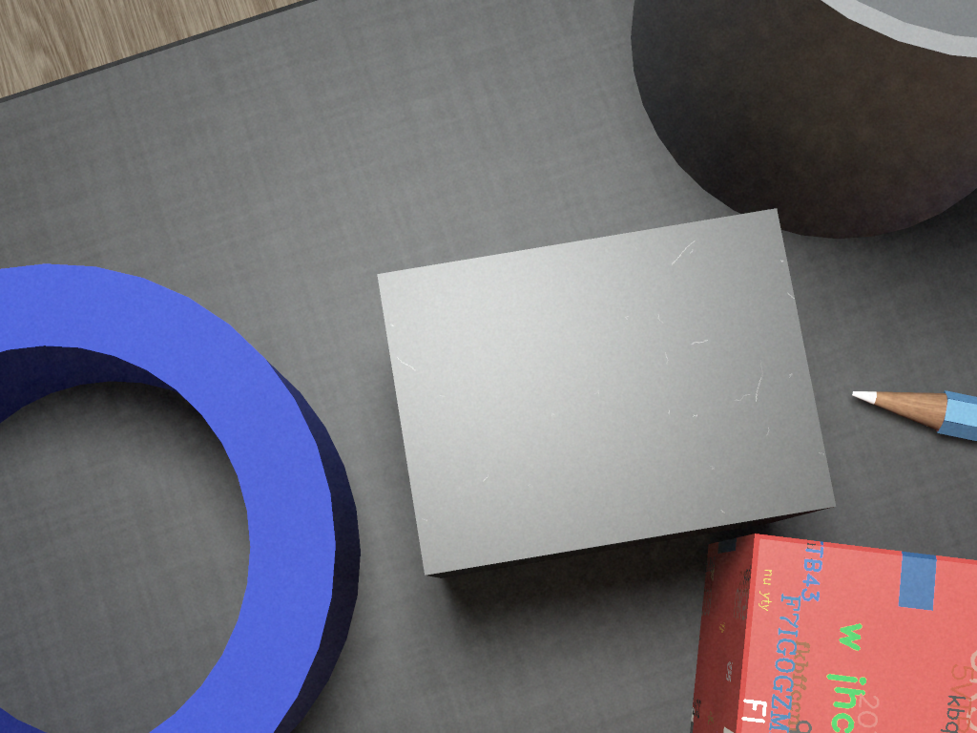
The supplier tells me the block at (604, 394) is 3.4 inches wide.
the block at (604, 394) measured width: 3.4 inches
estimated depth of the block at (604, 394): 12.6 inches
